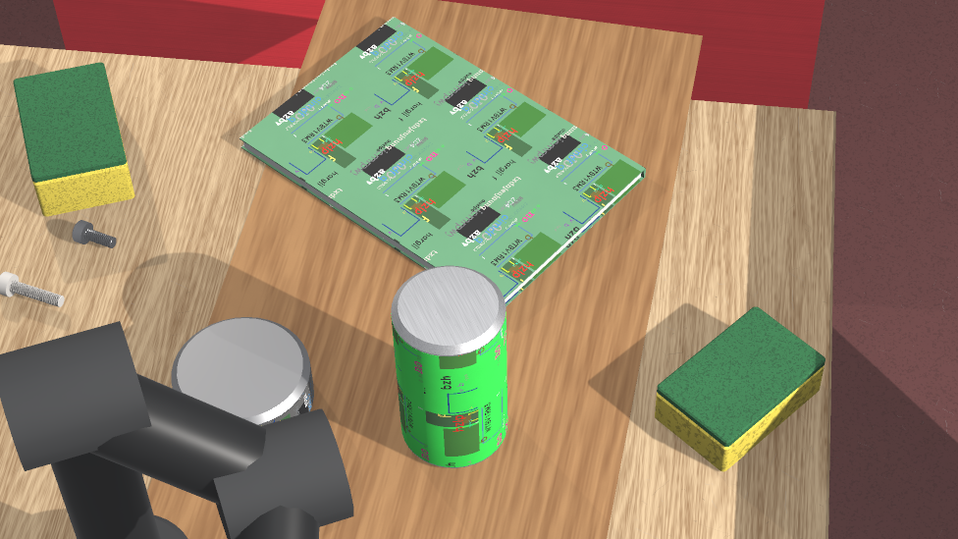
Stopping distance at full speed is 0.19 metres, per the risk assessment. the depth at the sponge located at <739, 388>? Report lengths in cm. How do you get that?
Actual span ≈ 6.6 cm
Edge pixels: (704, 347), (774, 428)
Apparent span = √((774 - 704)² + (428 - 347)²) = 107 px
Focal length ≈ 1960 px
Distance = focal length · actual span / apparent span = 1960 · 6.6 / 107 = 120.9 cm
